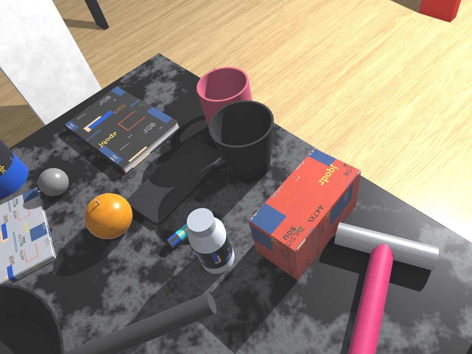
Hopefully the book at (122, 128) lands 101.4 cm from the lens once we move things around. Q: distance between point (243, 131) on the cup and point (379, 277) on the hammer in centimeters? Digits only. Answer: 27.2
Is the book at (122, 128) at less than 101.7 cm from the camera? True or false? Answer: True
